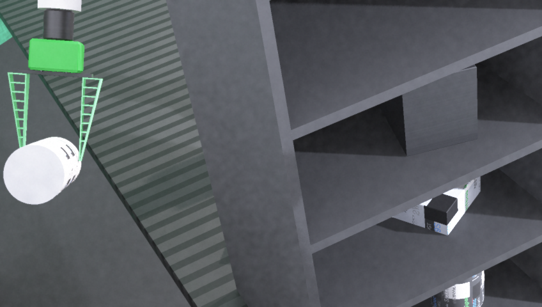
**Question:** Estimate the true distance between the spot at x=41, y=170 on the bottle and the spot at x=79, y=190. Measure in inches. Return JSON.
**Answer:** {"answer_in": 75.3}

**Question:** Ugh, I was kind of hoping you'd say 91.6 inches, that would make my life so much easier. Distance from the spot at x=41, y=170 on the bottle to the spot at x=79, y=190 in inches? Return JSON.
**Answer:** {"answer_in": 75.3}

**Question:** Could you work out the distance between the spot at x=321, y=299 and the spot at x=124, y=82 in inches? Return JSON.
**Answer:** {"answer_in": 35.6}

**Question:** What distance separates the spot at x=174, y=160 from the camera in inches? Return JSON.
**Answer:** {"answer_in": 62.9}

